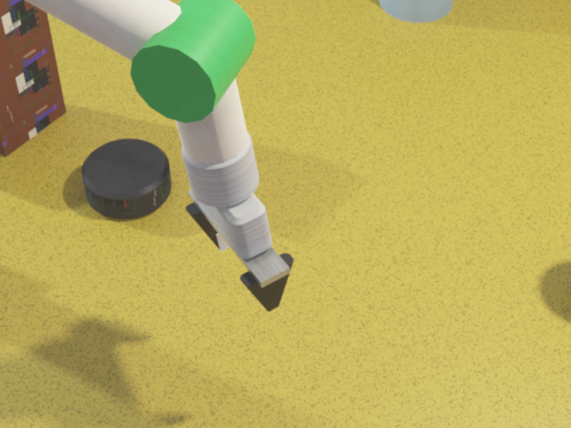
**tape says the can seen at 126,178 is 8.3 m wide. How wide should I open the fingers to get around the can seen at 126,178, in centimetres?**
It looks closer to 8.3 centimeters, so I'd double-check that 8.3 m.

